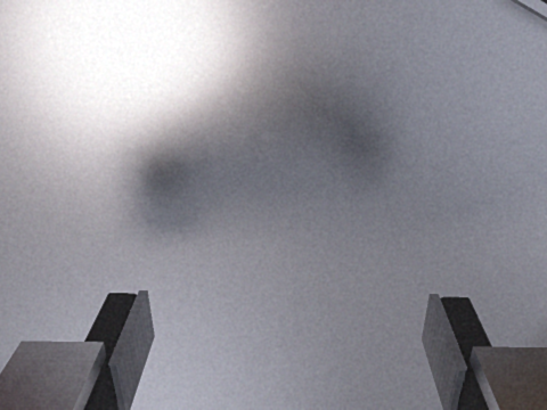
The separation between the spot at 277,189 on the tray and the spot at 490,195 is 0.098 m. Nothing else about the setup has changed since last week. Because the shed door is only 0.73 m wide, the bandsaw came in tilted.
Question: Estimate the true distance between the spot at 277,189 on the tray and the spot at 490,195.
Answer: It comes to 0.098 m.

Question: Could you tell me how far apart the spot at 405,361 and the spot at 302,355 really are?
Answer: It comes to 0.059 m.

